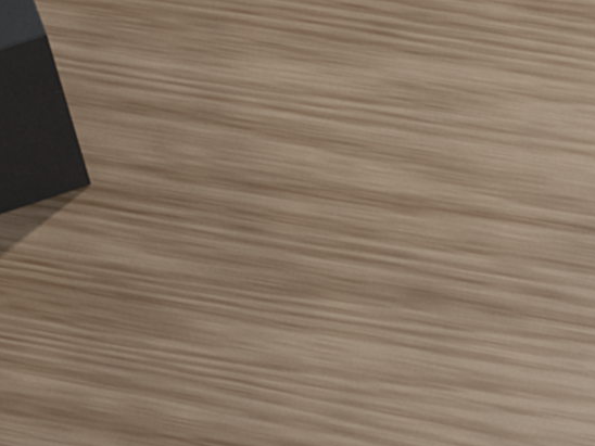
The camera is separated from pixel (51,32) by 0.858 m.
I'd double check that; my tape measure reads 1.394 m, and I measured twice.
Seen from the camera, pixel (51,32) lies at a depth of 1.394 m.
